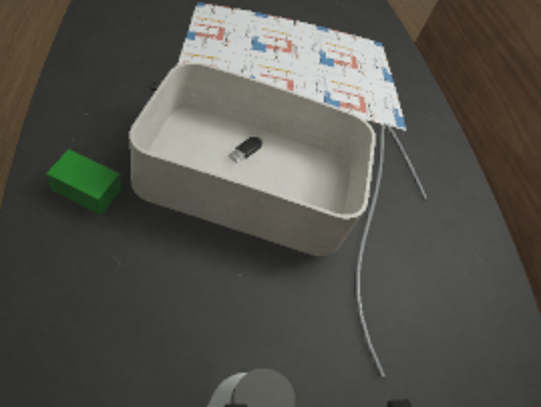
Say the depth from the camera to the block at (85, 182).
36.4 cm.
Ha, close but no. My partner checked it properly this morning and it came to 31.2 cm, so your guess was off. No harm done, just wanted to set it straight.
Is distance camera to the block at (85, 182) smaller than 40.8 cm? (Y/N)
Y.
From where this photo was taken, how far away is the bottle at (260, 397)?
16.6 cm.
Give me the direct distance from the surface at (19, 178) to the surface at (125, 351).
17.4 cm.
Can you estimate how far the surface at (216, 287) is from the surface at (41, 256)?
13.2 cm.
